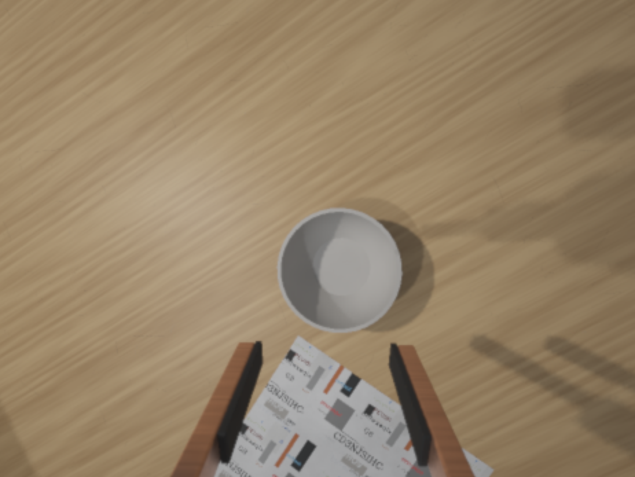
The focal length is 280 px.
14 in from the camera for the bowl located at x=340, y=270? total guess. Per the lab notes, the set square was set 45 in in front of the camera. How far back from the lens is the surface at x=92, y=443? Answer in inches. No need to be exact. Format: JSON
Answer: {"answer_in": 12}
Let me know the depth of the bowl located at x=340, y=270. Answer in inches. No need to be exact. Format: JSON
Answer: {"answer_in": 10}
